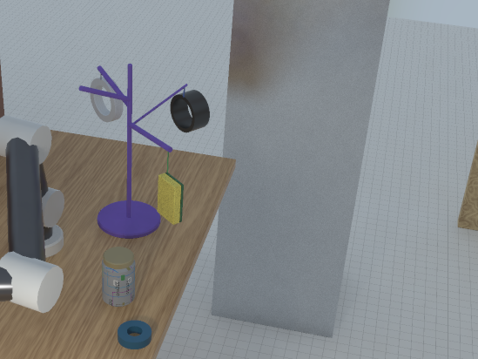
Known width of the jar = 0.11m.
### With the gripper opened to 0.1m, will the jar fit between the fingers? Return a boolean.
False

